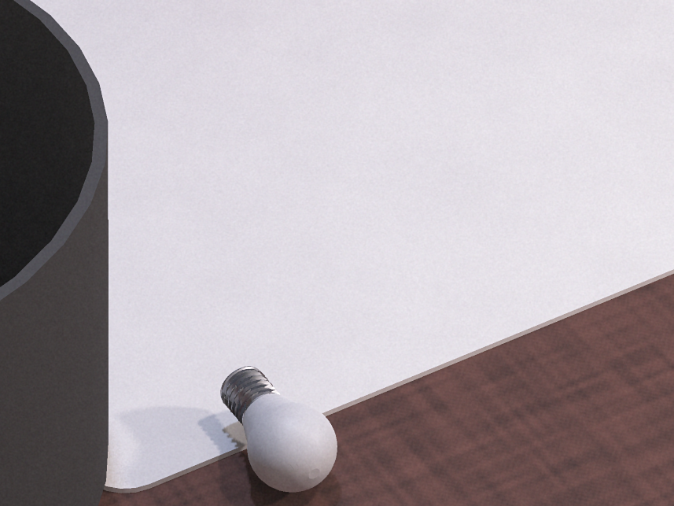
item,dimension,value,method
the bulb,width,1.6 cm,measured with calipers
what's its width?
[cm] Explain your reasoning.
Actual size = 1.6 cm (your figure)
Answer: 1.6 cm
